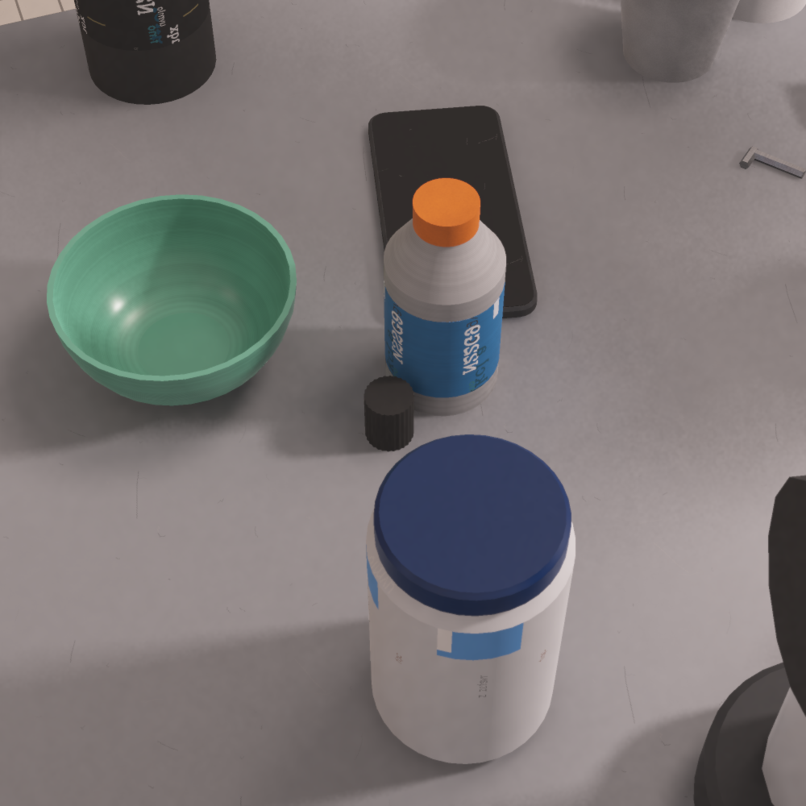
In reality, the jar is 0.075 metres wide.
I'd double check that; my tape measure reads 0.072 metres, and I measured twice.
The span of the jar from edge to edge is 0.072 metres.
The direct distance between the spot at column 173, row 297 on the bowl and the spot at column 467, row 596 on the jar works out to 0.306 metres.
